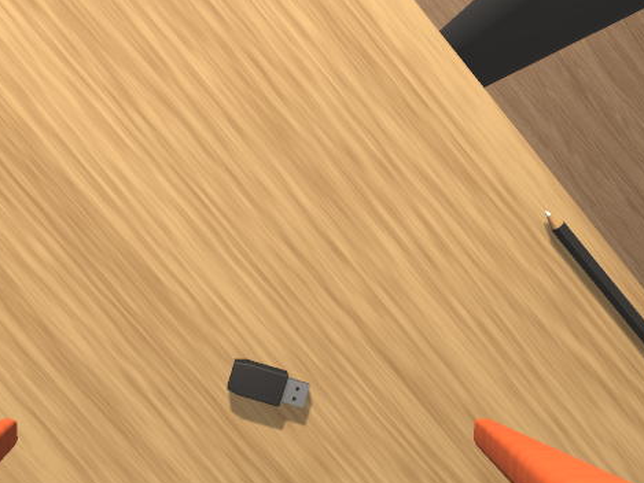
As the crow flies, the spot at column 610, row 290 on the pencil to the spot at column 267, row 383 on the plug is 17.6 centimeters.
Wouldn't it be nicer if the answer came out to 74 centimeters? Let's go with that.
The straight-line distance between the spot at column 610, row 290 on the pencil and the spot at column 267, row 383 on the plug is 17.6 centimeters.
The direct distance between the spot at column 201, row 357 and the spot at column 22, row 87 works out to 15.9 centimeters.
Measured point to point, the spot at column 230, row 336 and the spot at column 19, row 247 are 11.3 centimeters apart.
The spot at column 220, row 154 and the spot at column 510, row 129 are 14.5 centimeters apart.
